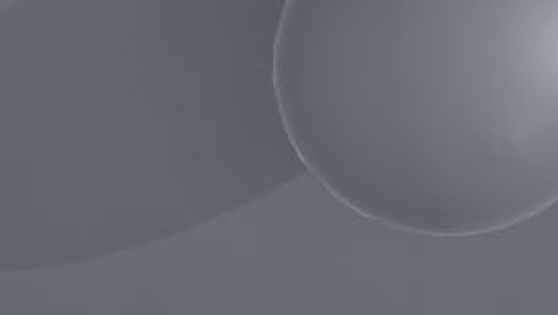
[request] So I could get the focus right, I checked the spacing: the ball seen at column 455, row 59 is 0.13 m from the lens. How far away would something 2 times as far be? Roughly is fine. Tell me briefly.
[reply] It works out to 0.26 m.
